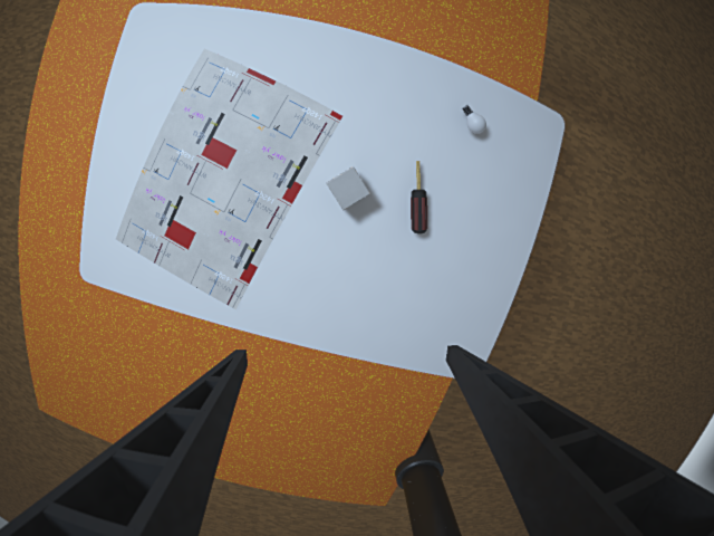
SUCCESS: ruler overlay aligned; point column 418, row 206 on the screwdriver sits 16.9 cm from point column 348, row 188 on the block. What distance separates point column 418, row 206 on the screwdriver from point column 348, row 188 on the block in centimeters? 16.9 cm
